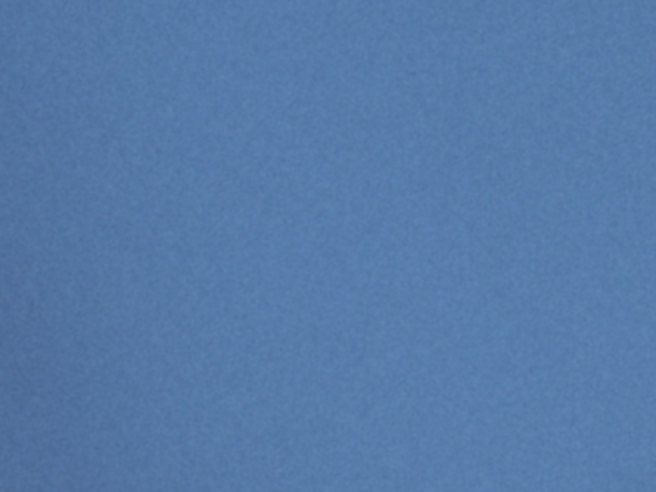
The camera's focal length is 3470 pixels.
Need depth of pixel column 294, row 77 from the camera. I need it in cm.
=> 51.4cm
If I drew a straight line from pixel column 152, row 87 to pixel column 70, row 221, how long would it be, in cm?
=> 2.4cm
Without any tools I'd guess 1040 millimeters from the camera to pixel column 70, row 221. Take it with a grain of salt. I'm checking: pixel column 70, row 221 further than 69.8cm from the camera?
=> no
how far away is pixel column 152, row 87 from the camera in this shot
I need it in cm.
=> 51.4cm
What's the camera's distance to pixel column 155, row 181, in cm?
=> 50.8cm
